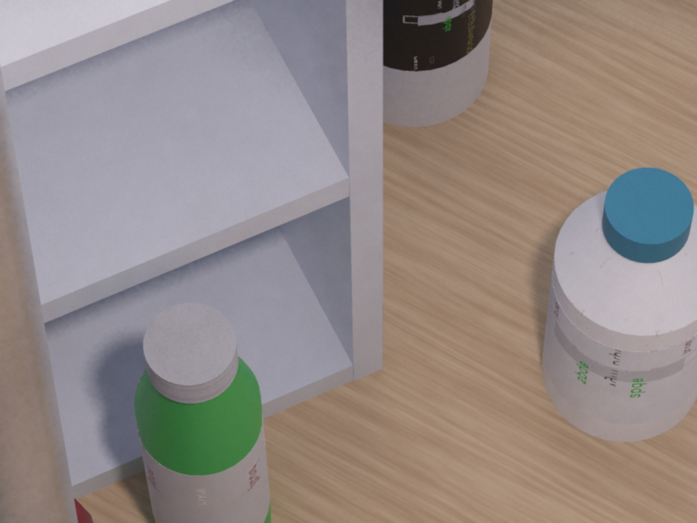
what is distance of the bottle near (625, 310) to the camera 92.2 centimeters
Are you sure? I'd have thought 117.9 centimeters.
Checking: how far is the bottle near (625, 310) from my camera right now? 92.2 centimeters
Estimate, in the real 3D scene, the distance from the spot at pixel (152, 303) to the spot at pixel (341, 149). 16.3 centimeters
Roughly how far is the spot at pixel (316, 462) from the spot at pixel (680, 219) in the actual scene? 17.7 centimeters
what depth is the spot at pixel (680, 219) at 90.5 centimeters
